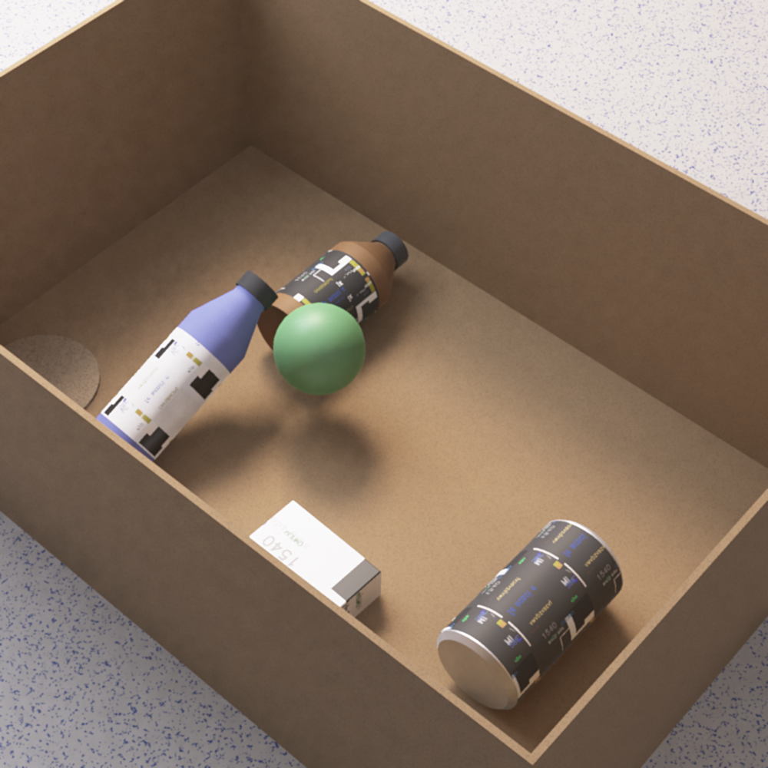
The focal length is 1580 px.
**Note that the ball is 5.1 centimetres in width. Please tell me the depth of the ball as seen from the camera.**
Approximately 86.1 centimetres.

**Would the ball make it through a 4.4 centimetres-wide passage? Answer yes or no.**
No.

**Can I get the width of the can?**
Approximately 5.1 centimetres.

